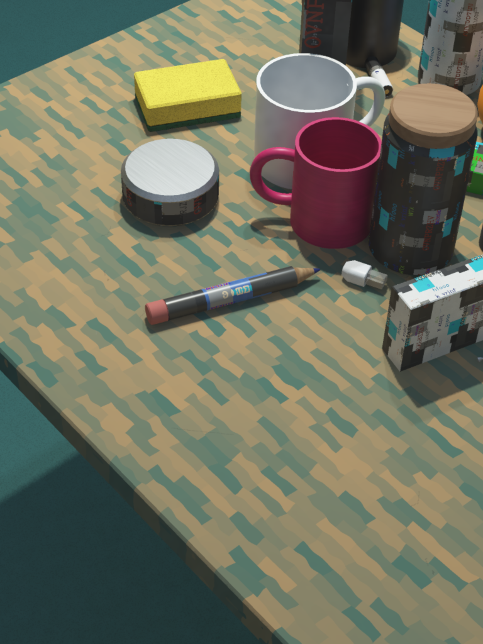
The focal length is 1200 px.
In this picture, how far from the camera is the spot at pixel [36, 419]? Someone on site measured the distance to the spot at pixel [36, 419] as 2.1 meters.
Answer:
2.1 meters.
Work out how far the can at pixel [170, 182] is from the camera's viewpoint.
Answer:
1.275 meters.
